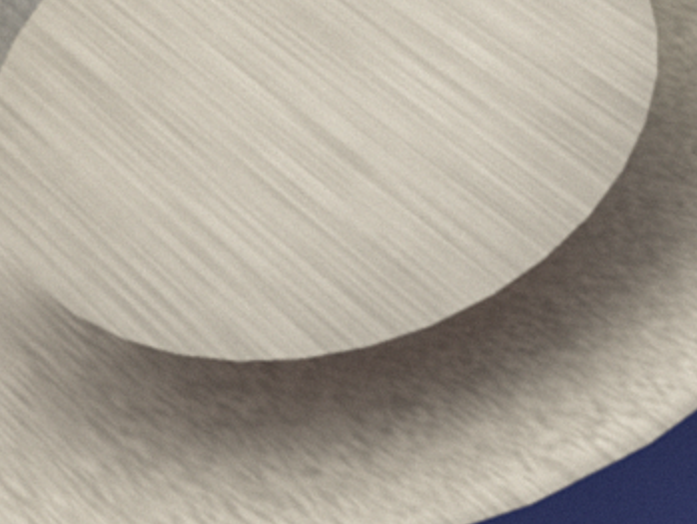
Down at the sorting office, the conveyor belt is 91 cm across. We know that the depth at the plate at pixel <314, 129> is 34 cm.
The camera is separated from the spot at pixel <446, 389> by 30 cm.
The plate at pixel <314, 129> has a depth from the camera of 34 cm.
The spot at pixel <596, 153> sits 33 cm from the camera.
